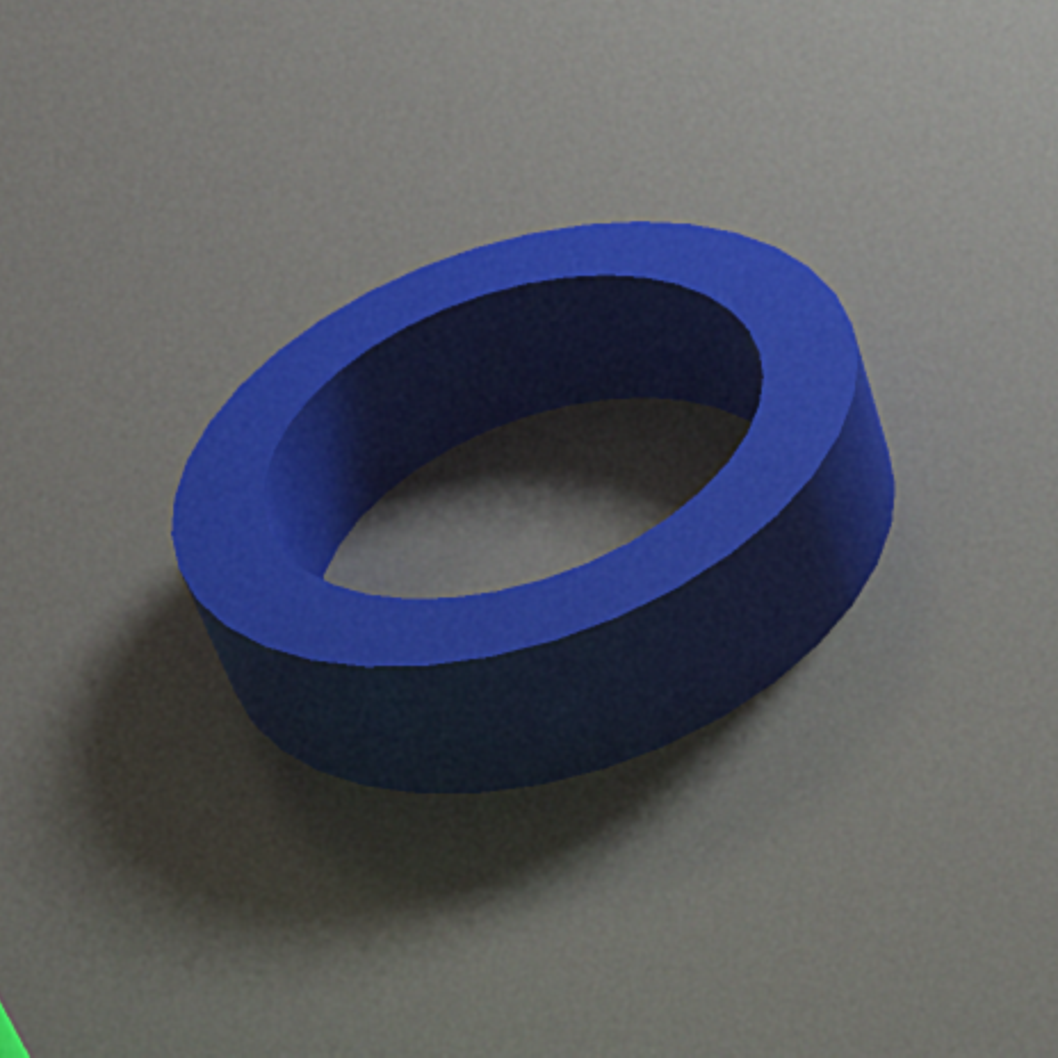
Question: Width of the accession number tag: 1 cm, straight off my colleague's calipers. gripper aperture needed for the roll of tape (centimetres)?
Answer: 10

